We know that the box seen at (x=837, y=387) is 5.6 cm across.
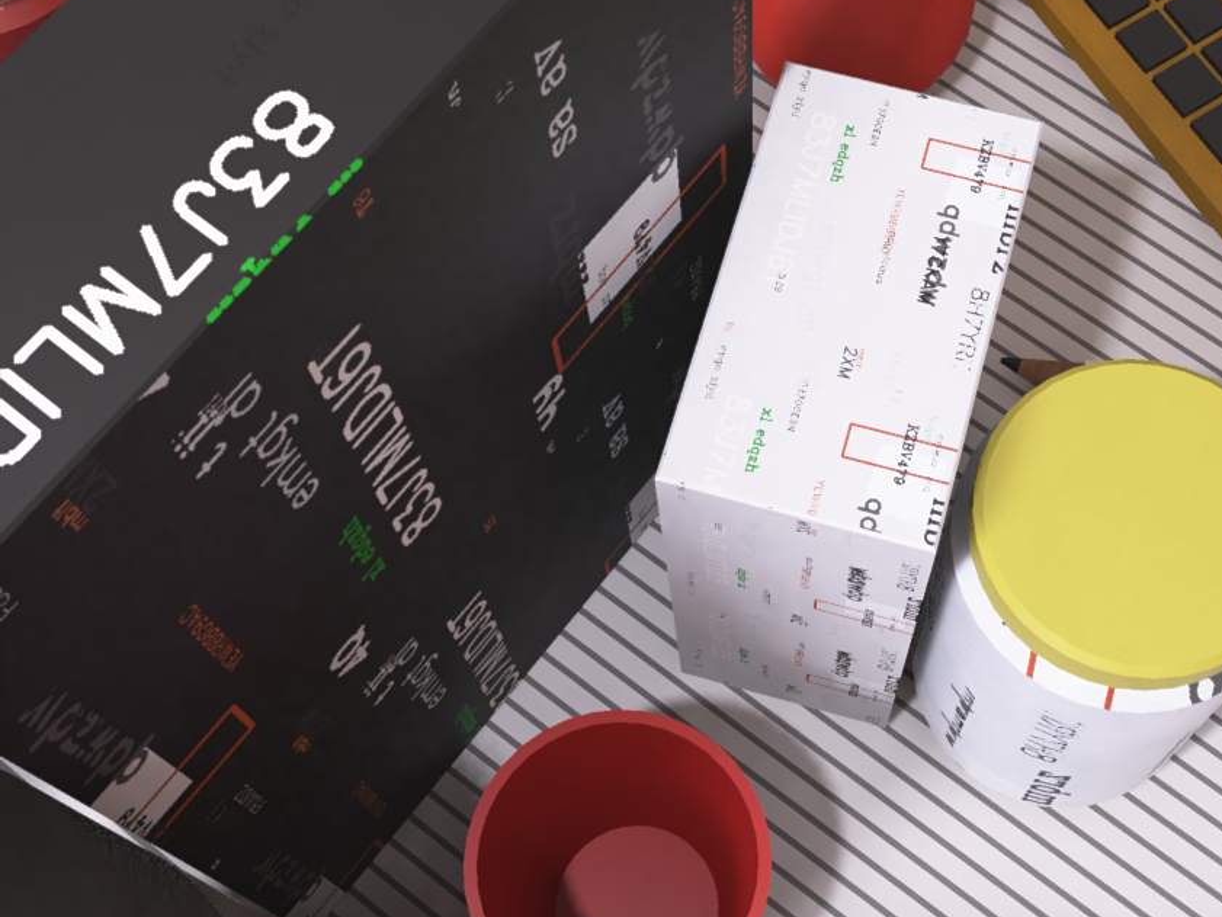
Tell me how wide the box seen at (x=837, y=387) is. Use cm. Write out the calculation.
Real size = 5.6 cm, as given
There's nothing to calculate: the width is 5.6 cm.
